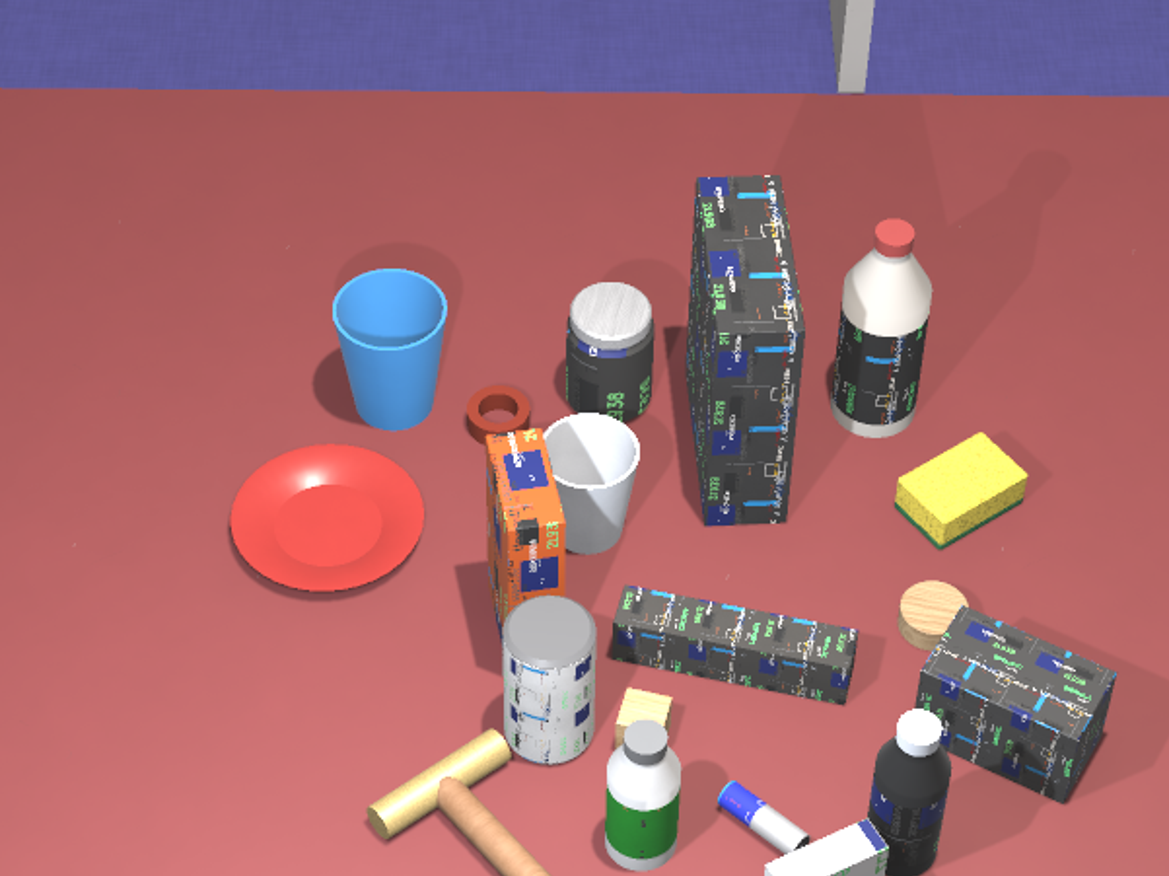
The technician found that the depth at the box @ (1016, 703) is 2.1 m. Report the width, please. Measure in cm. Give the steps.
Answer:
Depth ≈ 210.0 cm (as stated)
Edge pixels: (926, 664), (1097, 742)
Span in the image = √((1097 - 926)² + (742 - 664)²) = 188 px
Focal length ≈ 2940 px
Real span = depth × span in the image / focal length = 210.0 × 188 / 2940 = 13.4 cm
